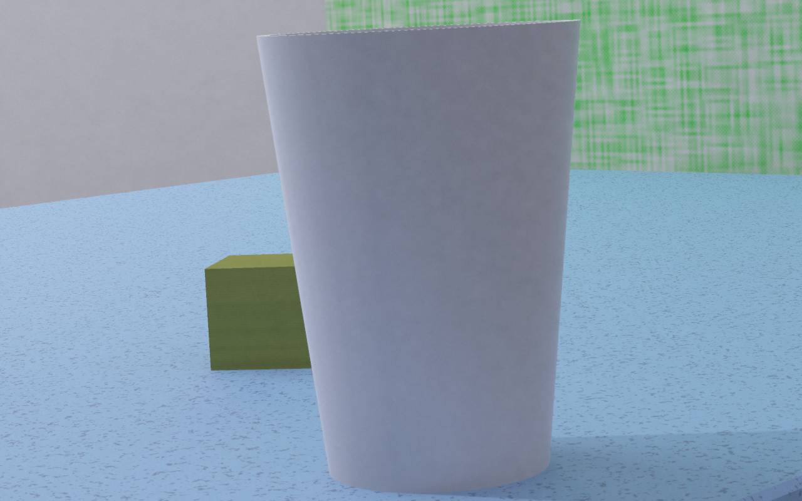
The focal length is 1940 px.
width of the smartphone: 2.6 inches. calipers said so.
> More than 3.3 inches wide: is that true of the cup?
No
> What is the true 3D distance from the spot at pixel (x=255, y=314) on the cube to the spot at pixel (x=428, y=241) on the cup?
7.2 inches
